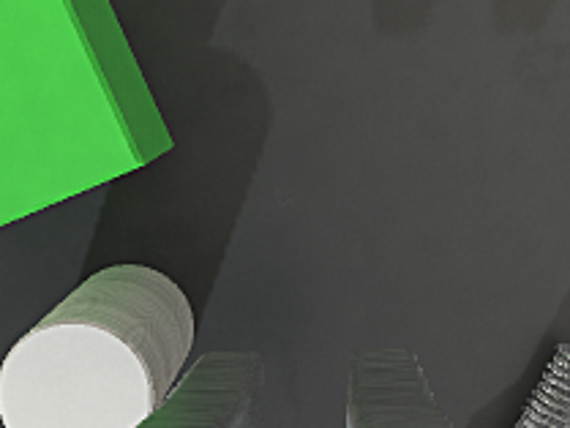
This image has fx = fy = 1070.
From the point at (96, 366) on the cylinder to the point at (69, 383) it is 0.005 m.
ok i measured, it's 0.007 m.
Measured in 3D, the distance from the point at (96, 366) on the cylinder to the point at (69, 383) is 0.007 m.
